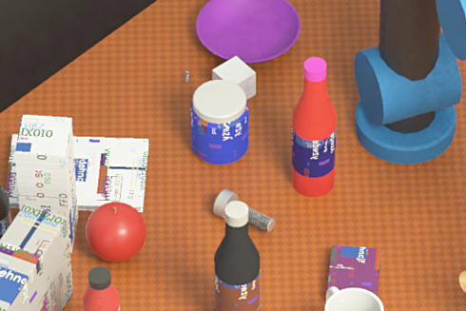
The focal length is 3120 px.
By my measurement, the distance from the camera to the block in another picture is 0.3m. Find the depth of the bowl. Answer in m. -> 4.6m
